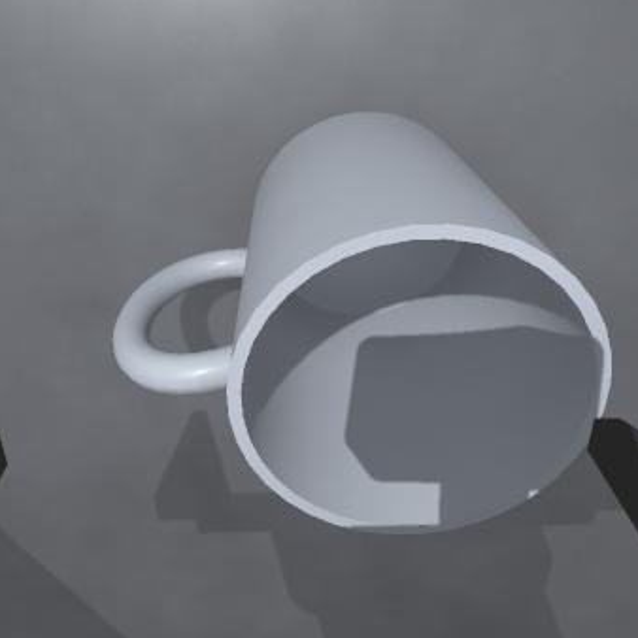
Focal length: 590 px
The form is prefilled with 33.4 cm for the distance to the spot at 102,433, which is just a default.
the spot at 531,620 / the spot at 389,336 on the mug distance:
21.3 cm
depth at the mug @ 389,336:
21.8 cm
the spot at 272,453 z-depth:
14.4 cm
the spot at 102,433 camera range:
26.4 cm
